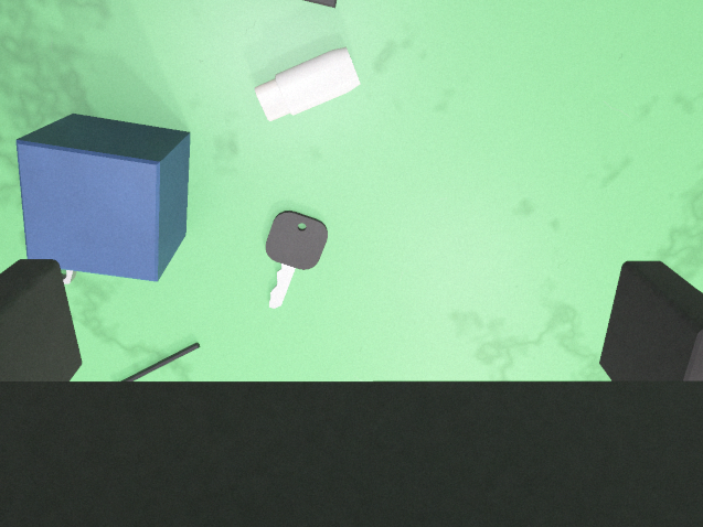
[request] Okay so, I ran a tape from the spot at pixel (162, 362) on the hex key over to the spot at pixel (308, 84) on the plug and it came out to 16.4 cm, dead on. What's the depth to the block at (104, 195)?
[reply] 20.1 cm
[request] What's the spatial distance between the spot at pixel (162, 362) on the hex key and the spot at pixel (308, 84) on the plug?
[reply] 16.4 cm
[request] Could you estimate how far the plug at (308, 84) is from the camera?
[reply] 22.3 cm
